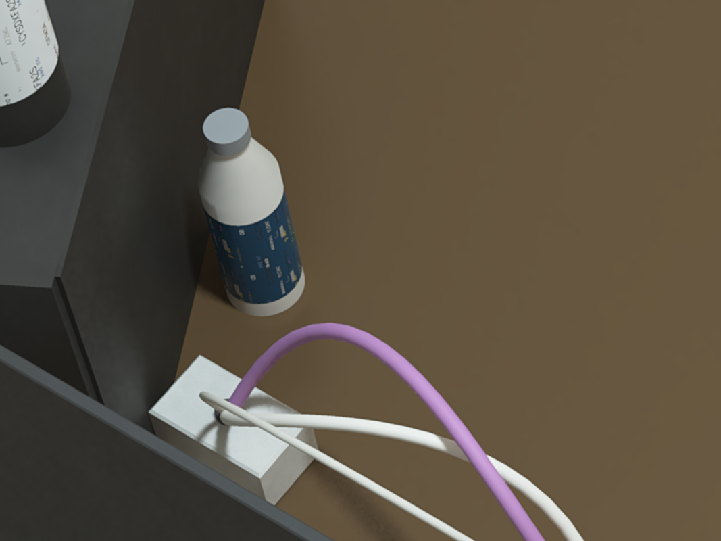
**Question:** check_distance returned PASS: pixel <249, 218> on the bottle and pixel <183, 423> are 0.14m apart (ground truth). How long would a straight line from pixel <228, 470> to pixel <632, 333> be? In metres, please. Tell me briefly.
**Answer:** The segment joining pixel <228, 470> and pixel <632, 333> has a length of 0.29m.

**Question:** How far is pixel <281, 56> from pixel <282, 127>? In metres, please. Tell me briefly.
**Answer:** Straight-line distance, pixel <281, 56> to pixel <282, 127>: 0.07m.

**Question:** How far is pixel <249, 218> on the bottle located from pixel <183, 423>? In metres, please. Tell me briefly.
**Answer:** Taking depth into account, pixel <249, 218> on the bottle and pixel <183, 423> are 0.14m apart.

